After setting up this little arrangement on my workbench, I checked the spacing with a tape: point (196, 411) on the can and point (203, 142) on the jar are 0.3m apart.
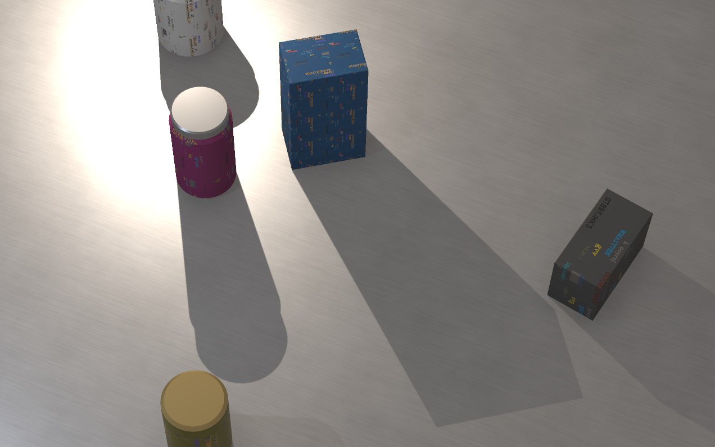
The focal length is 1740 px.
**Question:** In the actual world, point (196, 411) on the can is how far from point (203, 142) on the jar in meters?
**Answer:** 0.3m

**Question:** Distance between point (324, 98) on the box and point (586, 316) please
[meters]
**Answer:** 0.4m

